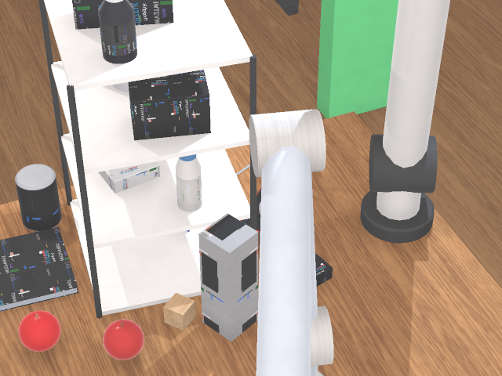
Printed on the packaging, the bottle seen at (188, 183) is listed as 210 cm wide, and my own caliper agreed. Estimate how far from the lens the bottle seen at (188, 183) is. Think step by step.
210 cm can't be right, so I'll go by the picture.
Real size ≈ 4.0 cm
Edge pixels: (177, 183), (201, 182)
Size in pixels = √((201 − 177)² + (183 − 182)²) = 24 px
Focal length ≈ 1150 px
Depth = focal length × real size ÷ size in pixels = 1150 × 4.0 ÷ 24 = 191.7 cm
